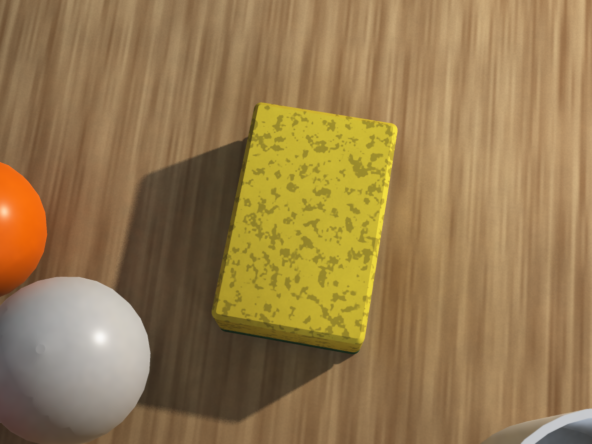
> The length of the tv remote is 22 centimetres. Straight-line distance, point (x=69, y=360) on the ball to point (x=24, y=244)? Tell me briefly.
Roughly 6.3 centimetres in a straight line.
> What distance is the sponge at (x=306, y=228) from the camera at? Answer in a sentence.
Its depth is about 35.5 centimetres.
